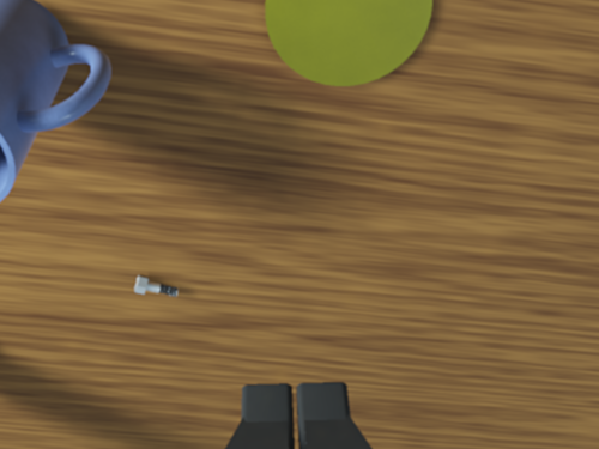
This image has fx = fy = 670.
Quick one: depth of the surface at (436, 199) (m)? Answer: Approx. 0.466 m.
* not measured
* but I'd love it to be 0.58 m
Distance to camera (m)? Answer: Approx. 0.466 m.
